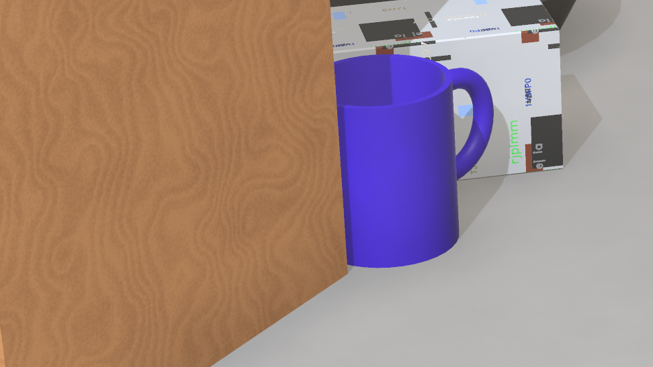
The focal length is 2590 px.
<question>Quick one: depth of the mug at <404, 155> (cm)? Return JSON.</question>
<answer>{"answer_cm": 115.6}</answer>
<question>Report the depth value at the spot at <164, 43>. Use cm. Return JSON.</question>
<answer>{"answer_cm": 103.1}</answer>
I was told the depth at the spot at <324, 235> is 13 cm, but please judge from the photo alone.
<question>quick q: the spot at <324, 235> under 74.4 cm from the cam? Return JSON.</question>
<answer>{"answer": false}</answer>
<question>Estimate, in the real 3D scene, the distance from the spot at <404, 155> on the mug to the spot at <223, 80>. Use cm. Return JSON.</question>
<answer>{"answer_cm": 12.1}</answer>
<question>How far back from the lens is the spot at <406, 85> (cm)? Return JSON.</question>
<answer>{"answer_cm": 120.7}</answer>
